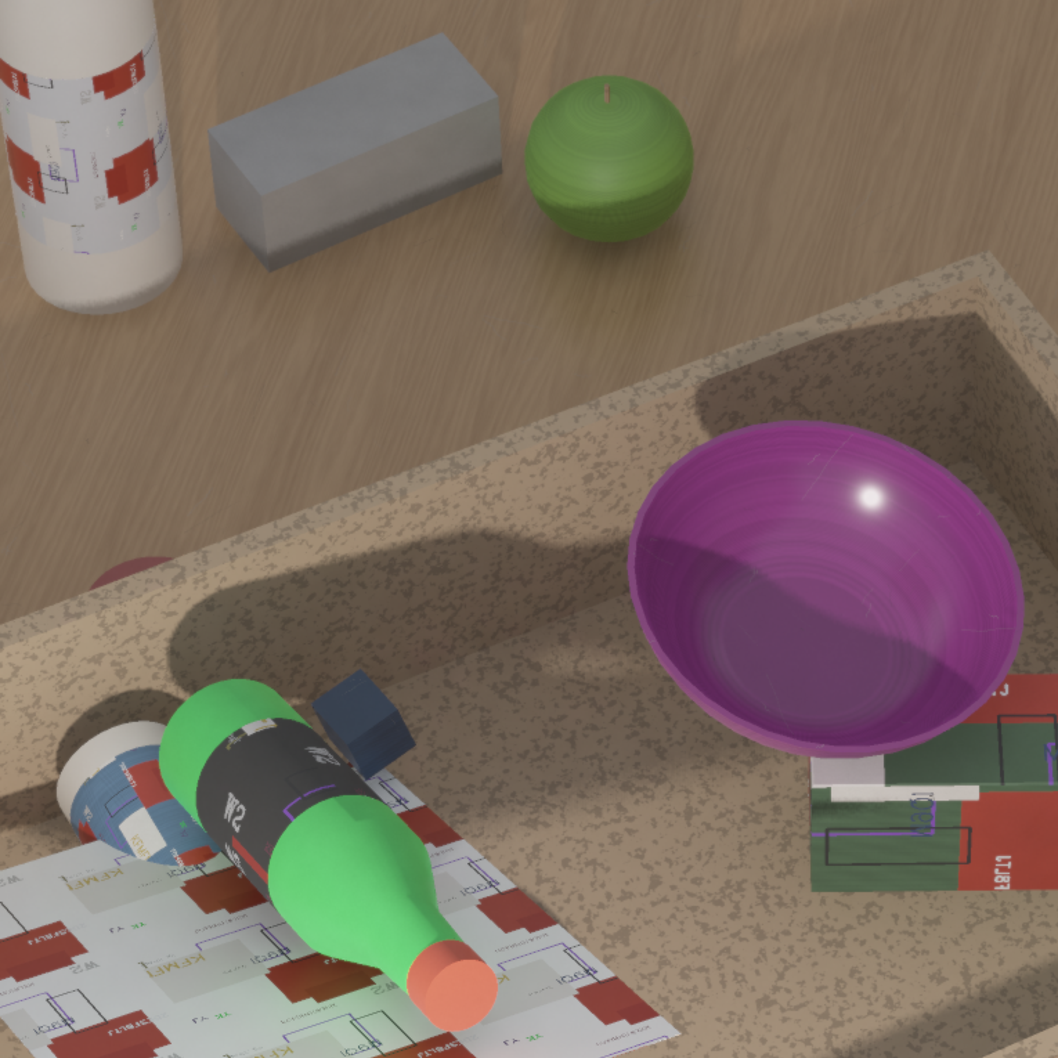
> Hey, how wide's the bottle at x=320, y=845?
0.06 m
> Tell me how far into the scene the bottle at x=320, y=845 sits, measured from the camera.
1.98 m
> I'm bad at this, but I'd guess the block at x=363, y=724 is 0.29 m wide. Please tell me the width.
0.03 m
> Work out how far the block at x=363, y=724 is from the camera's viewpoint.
2.15 m
